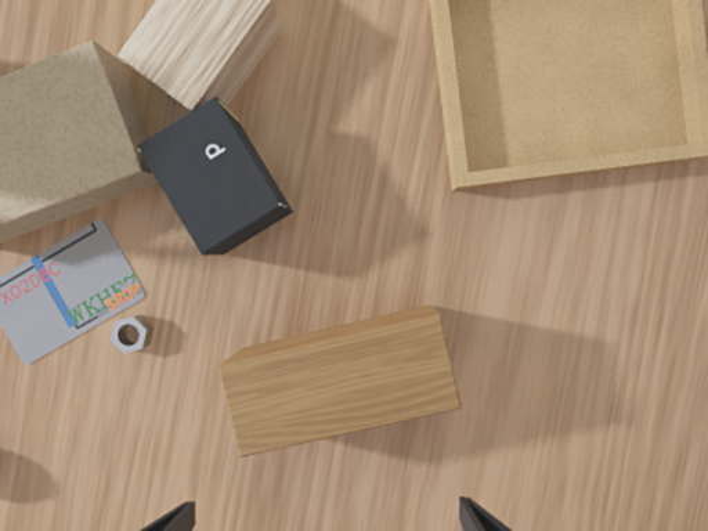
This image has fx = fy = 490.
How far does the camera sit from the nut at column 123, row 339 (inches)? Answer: Depth: 11.3 in.
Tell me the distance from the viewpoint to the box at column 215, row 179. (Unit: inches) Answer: Roughly 9.8 in.
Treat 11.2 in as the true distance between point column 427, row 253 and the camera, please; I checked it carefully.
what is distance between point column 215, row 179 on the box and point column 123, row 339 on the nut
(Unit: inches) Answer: I get 4.5 in.
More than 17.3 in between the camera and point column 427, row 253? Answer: No.
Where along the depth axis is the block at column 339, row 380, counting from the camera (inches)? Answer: The depth is 9.4 in.
